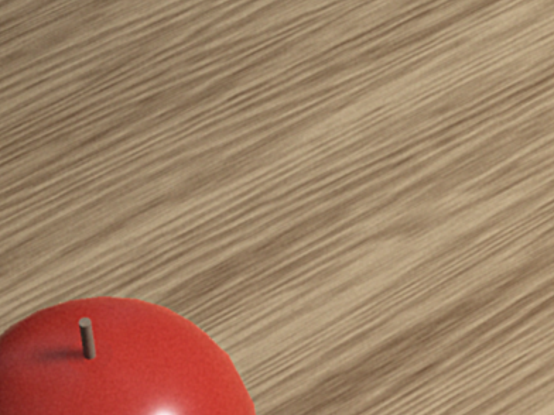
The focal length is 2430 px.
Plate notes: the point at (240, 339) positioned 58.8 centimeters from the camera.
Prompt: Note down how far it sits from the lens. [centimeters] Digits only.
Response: 58.8

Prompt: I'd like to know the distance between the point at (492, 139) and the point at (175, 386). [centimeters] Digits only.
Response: 16.3

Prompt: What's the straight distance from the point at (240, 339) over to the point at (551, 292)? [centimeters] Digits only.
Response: 7.7

